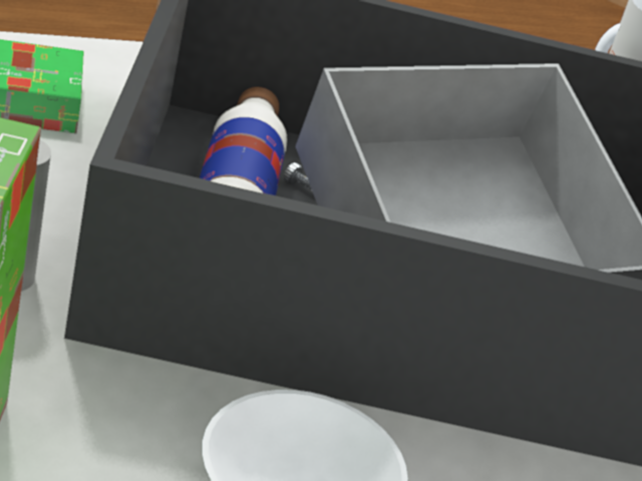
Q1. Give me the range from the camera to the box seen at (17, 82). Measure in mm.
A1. Approx. 989 mm

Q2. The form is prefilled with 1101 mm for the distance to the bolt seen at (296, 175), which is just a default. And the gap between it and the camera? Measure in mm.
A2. Approx. 1002 mm

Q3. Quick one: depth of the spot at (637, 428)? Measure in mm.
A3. Approx. 824 mm

